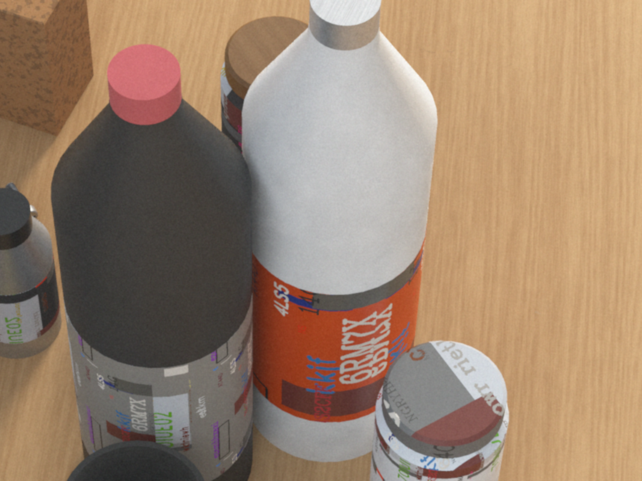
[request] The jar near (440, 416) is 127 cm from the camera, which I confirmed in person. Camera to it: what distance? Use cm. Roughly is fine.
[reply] 127 cm
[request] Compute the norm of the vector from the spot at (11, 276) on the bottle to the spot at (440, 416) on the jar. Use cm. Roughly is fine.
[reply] 31 cm
